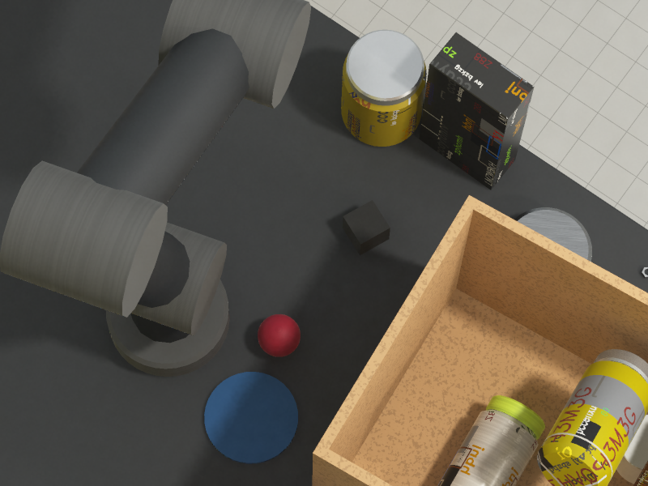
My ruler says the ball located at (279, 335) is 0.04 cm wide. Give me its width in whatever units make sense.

0.04 cm can't be right. It looks like about 0.04 m.

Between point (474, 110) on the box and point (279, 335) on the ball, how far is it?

0.27 m

